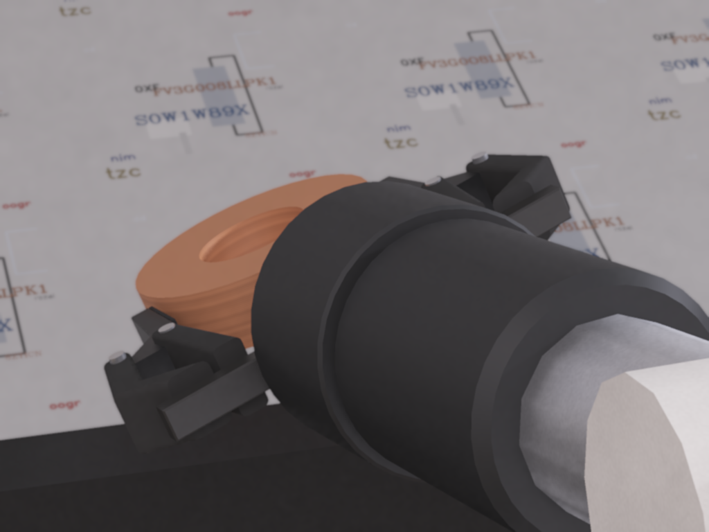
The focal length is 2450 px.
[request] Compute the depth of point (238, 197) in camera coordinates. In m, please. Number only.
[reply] 2.335
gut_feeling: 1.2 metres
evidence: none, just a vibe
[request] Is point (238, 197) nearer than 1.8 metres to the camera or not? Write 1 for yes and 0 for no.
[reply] 0
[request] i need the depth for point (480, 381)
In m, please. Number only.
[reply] 0.492
